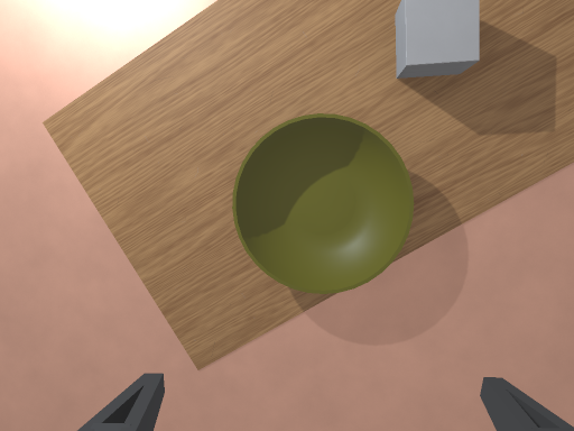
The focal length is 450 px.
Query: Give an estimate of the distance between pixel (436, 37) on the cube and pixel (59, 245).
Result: Close to 0.385 meters.
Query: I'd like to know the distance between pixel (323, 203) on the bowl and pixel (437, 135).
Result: roughly 0.116 meters
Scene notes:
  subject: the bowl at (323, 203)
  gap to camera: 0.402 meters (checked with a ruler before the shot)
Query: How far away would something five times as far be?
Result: That comes to 2.01 meters.
